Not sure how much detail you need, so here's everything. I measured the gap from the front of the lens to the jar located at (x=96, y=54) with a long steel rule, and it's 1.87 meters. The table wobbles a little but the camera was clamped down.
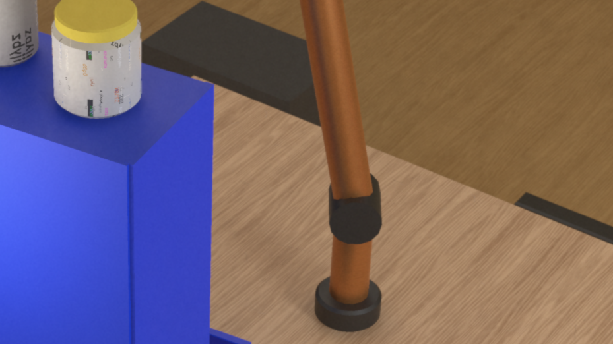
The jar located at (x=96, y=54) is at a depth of 1.87 meters.
